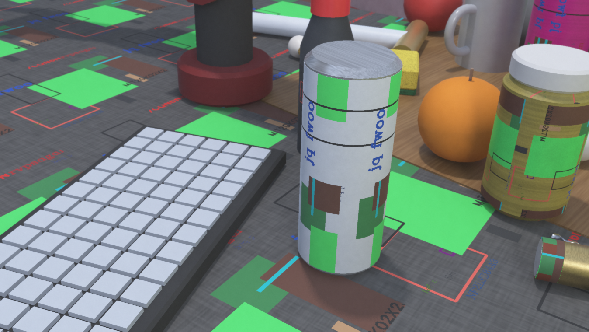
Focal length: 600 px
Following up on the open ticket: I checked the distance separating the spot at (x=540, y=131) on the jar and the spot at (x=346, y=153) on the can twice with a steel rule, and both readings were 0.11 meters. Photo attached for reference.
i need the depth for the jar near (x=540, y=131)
Depth: 0.294 meters.

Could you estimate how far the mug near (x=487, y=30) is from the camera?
That's 0.503 meters.

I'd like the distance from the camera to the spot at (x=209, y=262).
0.281 meters.

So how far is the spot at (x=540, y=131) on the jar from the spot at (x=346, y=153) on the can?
0.11 meters

